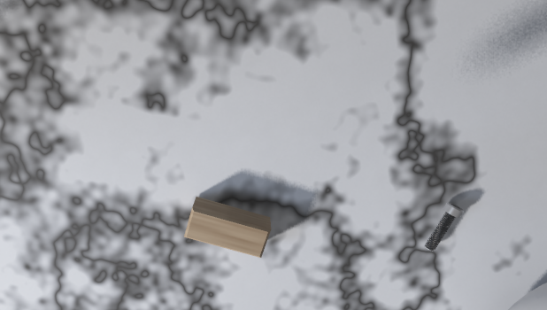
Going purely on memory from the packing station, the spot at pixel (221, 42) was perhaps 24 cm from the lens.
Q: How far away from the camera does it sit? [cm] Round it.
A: About 20 cm.
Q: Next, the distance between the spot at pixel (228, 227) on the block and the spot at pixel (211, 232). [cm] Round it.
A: About 1 cm.
